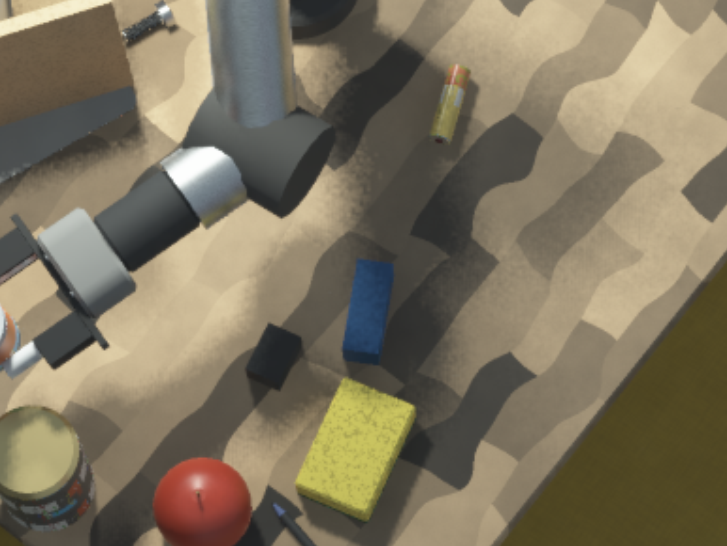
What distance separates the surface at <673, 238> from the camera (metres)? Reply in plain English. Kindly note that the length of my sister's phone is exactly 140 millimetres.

The surface at <673, 238> sits 2.43 meters from the camera.

